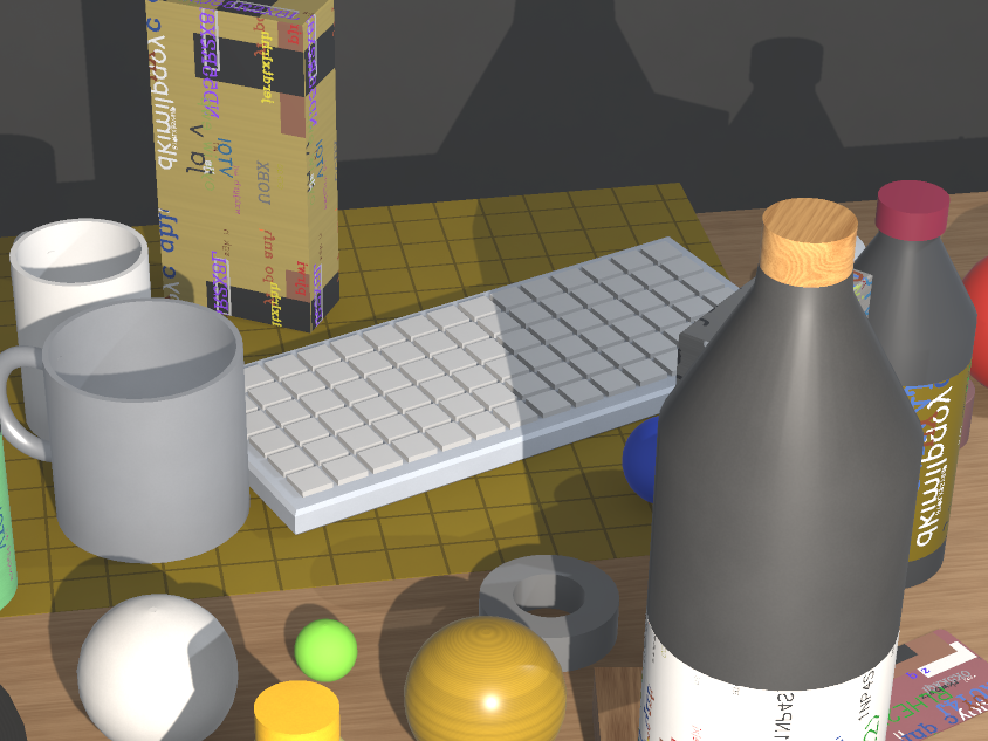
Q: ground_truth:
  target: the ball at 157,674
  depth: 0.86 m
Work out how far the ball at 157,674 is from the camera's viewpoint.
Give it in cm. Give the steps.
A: Depth ≈ 86.0 cm (given)
No estimate is needed, so the answer is 86.0 cm.
